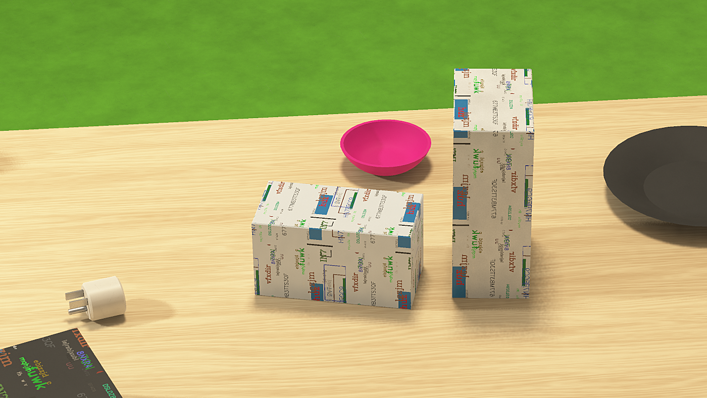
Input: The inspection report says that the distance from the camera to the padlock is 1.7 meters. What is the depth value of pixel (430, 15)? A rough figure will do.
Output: 4 meters
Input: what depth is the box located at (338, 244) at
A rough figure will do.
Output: 1.8 meters
